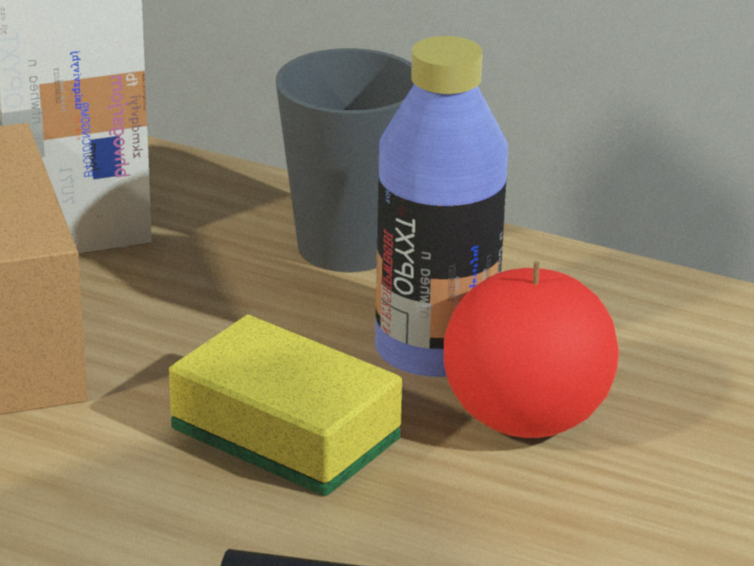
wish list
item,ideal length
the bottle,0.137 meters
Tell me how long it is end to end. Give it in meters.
approx. 0.154 meters

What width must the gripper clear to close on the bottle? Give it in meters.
approx. 0.055 meters

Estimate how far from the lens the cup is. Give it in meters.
approx. 1.032 meters

